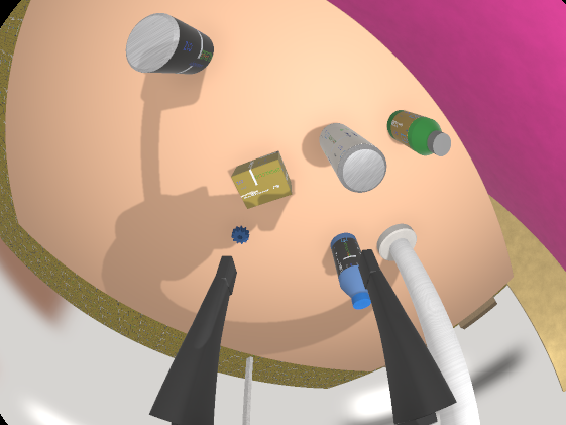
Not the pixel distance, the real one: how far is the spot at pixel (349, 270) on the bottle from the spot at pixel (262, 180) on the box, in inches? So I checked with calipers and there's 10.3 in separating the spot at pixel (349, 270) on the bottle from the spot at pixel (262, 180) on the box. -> 10.3 in.
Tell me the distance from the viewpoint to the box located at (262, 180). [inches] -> 15.9 in.
